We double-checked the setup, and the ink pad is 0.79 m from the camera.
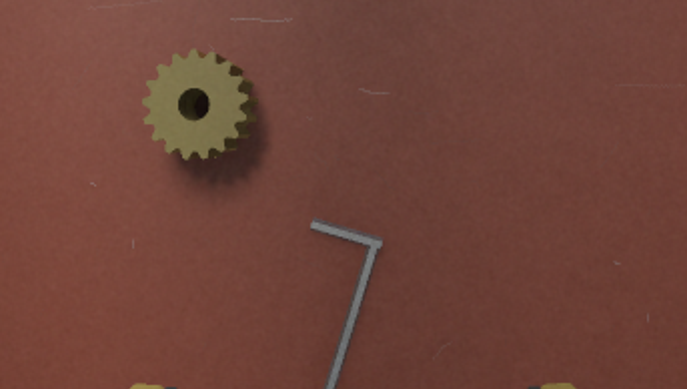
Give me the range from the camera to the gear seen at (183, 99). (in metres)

Relative to the camera, the gear seen at (183, 99) sits at a depth of 0.21 m.

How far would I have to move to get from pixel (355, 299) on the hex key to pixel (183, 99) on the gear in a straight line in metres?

The 3D distance between pixel (355, 299) on the hex key and pixel (183, 99) on the gear comes to 0.09 m.

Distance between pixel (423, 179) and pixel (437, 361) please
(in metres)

In the real scene, pixel (423, 179) and pixel (437, 361) are separated by 0.07 m, point to point.

